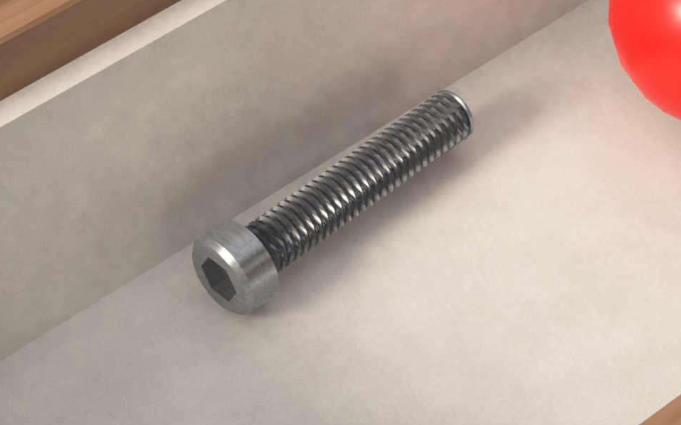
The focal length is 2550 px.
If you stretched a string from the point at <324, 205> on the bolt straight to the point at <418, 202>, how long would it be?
approximately 3.6 centimetres
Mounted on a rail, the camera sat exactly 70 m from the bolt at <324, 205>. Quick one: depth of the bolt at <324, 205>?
Roughly 70.2 centimetres. The 70 m figure must have the wrong number or unit.
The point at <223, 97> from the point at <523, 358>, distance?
approximately 10.8 centimetres
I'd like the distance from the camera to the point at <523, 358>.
approximately 68.3 centimetres
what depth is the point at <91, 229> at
approximately 68.6 centimetres
